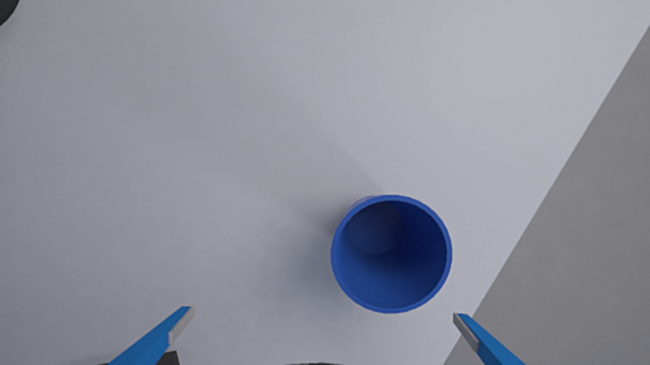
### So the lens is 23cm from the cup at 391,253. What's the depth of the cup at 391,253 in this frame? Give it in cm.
23cm

